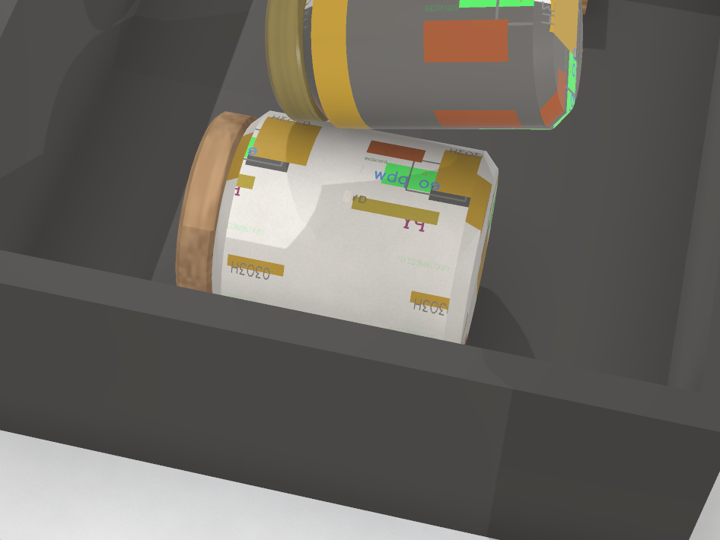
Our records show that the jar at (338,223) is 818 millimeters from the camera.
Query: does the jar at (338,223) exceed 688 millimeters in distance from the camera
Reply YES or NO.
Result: YES
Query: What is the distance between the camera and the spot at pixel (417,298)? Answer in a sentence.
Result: The depth is 817 millimeters.
